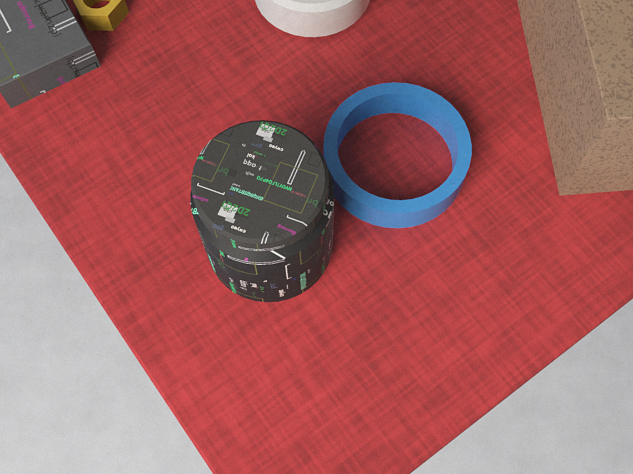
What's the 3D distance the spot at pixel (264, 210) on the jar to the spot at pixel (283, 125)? About 5.1 cm
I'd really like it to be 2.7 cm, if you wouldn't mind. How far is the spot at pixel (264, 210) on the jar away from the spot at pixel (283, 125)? About 5.1 cm
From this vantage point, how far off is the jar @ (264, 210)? About 41.5 cm
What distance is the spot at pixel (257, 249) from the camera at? About 41.7 cm
